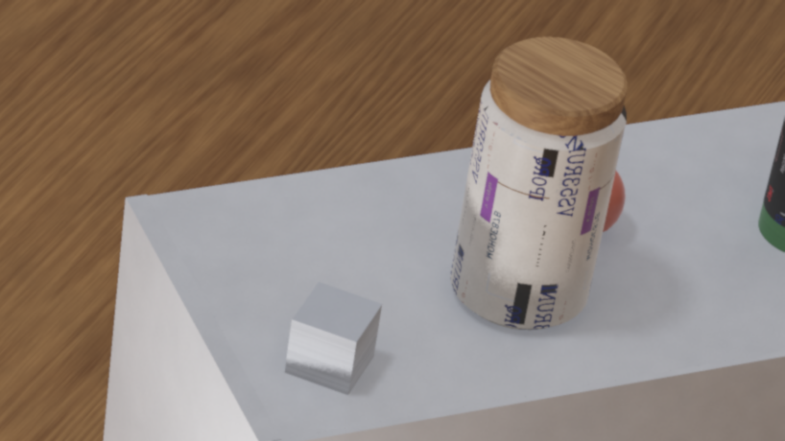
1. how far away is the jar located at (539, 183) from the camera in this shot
It's about 1.58 m away.
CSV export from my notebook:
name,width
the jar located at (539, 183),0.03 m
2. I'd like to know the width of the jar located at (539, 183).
0.03 m wide.
